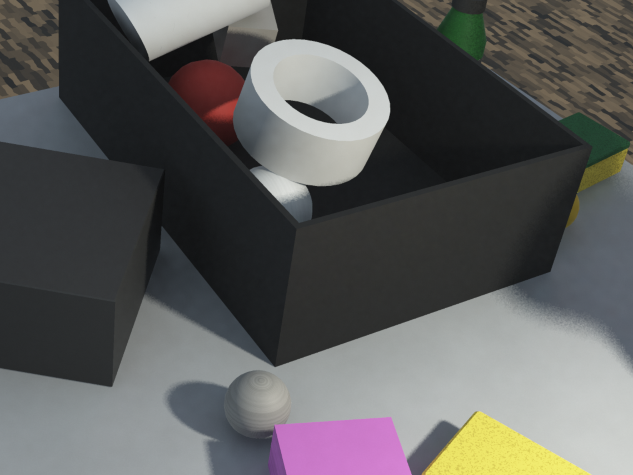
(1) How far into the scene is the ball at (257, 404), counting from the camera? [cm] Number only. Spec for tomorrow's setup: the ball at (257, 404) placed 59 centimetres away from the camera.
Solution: 69
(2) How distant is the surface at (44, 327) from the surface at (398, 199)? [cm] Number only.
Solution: 24.3
